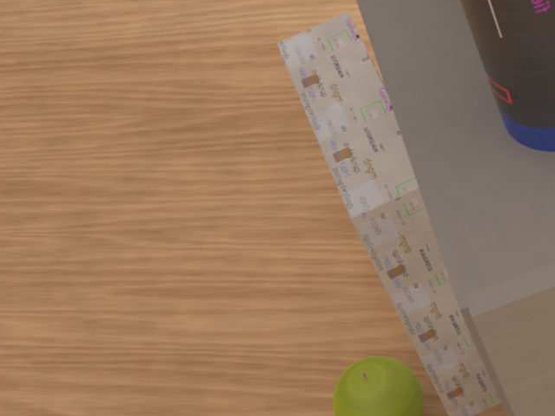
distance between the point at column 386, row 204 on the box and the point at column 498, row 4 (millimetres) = 444
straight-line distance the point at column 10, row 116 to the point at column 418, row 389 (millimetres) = 615
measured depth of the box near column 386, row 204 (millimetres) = 1016
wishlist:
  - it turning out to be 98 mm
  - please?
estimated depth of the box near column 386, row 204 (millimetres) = 1016
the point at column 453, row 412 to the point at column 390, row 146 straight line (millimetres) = 257
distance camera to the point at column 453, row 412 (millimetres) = 1196
